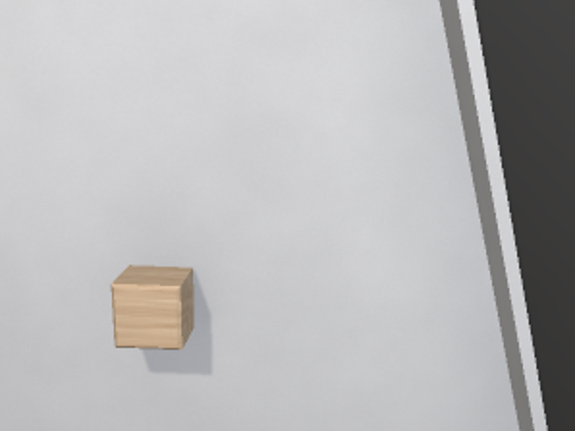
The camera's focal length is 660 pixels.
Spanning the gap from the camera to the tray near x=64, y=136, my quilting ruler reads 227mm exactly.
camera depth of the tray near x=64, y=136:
227mm
